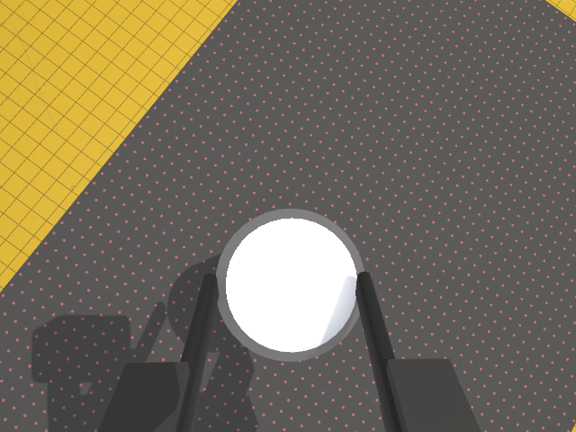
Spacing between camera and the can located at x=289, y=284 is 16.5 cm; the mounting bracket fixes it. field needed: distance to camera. 16.5 cm
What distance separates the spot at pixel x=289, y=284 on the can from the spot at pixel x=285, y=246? about 1.6 cm
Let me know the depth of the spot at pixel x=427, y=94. about 35.7 cm
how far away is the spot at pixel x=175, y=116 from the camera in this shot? about 33.6 cm
